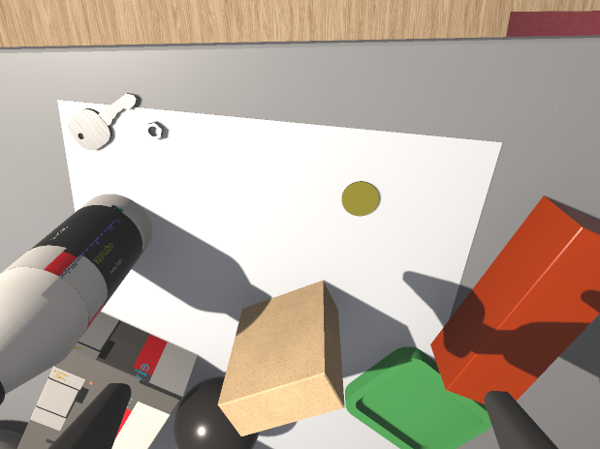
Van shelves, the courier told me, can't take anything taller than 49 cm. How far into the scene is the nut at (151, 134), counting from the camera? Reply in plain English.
Measured from the camera, the nut at (151, 134) is 26 cm away.
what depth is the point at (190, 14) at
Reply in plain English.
The range from the camera to the point at (190, 14) is 96 cm.
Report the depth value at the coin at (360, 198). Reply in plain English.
The camera is separated from the coin at (360, 198) by 28 cm.
